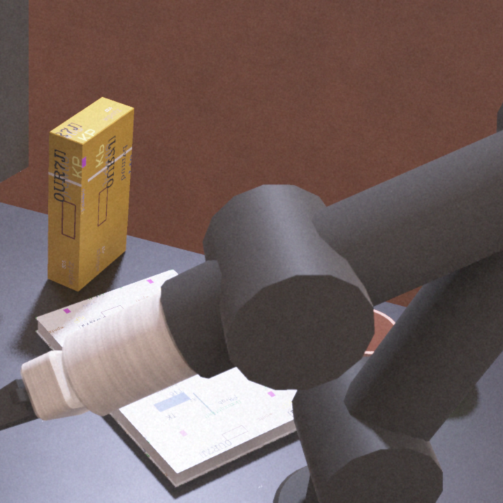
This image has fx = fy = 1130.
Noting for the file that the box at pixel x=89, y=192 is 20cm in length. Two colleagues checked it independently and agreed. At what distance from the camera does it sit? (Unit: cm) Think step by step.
Actual size = 20.0 cm (as stated)
Opposite edges: (81, 288), (92, 103)
Size in pixels = √((92 - 81)² + (288 - 103)²) = 185 px
Distance from the camera = focal length × actual size / size in pixels = 1130 × 20.0 / 185 = 122.2 cm
